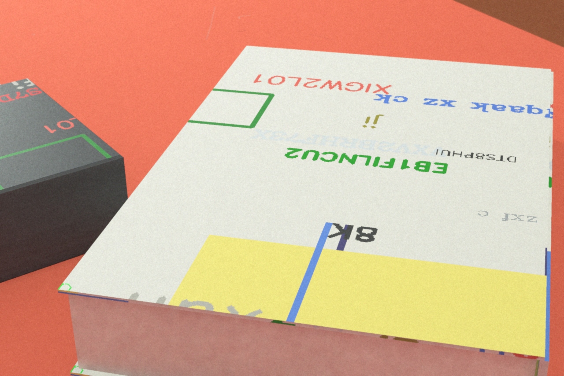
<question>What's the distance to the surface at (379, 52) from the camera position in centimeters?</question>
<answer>approx. 45.2 centimeters</answer>
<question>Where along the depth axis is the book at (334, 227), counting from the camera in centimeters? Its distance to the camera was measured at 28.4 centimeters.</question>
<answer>28.4 centimeters</answer>
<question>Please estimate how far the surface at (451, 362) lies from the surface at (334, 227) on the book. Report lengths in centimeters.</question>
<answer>approx. 5.9 centimeters</answer>
